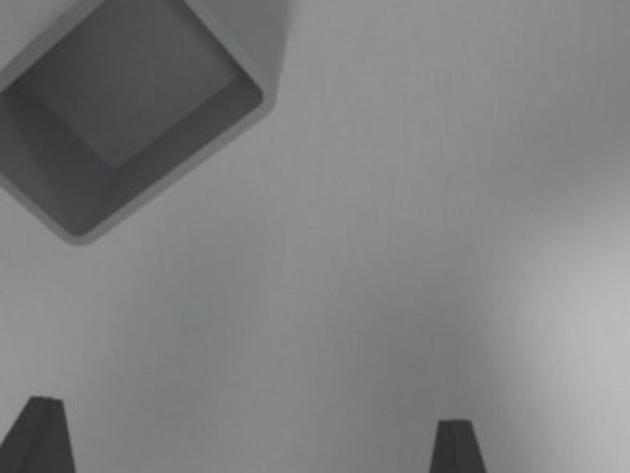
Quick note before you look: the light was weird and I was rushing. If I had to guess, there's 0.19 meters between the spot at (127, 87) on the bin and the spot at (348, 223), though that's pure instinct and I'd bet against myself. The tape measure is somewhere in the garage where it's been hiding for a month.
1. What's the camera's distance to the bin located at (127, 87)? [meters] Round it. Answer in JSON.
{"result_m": 0.47}
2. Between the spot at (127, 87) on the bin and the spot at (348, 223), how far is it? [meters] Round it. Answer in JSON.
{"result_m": 0.17}
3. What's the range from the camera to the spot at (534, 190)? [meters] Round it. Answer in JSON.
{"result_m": 0.5}
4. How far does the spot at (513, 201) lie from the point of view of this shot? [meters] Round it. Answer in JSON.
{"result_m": 0.51}
